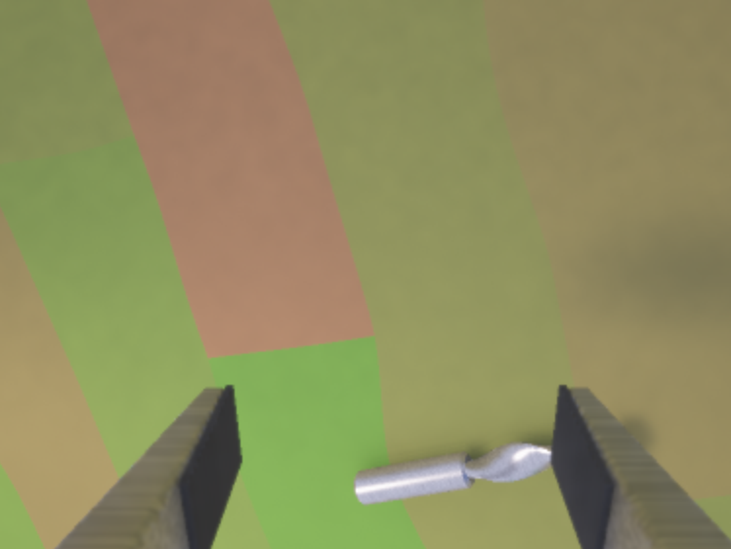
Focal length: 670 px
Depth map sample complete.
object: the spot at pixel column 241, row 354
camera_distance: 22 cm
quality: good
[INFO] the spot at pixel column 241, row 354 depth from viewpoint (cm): 22
